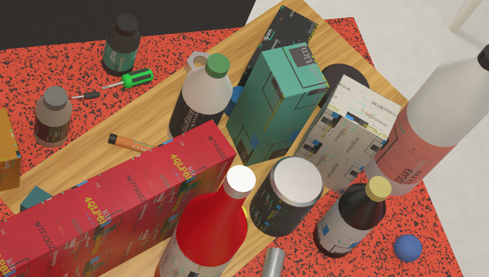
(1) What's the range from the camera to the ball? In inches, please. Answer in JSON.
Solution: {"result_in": 45.5}
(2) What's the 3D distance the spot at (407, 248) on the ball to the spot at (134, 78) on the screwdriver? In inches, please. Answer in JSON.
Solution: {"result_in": 18}
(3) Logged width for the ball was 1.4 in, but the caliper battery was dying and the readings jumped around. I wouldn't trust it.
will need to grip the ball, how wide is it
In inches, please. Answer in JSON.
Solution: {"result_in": 1.5}
